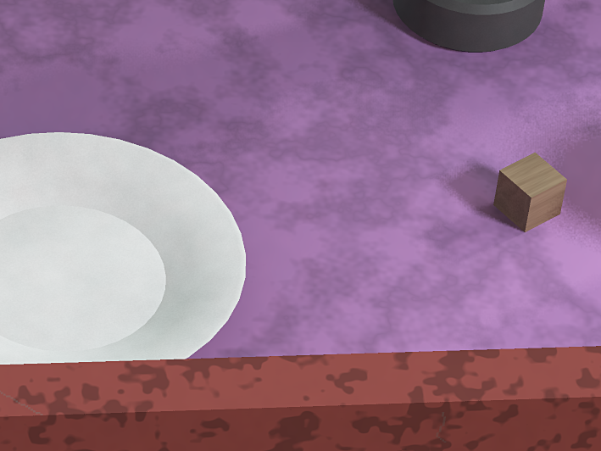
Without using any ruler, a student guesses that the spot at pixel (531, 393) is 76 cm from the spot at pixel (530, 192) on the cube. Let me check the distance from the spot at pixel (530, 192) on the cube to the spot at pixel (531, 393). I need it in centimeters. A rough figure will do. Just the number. 69
